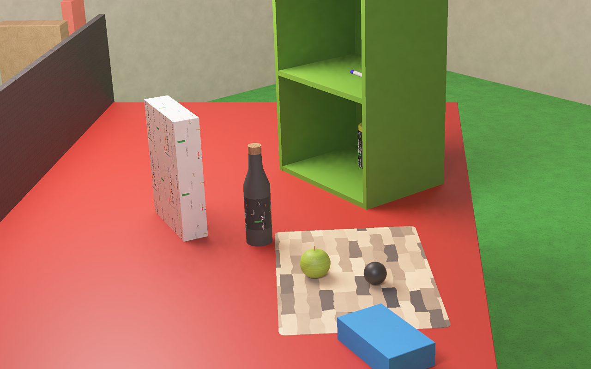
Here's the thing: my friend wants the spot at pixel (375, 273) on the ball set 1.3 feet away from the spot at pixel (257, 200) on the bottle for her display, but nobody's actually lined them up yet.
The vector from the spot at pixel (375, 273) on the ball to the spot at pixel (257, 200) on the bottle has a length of 1.1 feet.
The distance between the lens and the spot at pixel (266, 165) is 8.7 feet.
